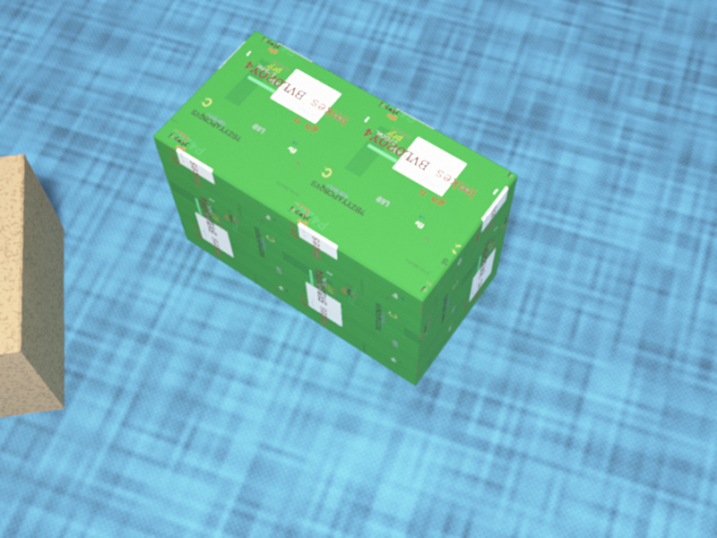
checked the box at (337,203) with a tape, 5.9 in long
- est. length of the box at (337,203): 5.9 in
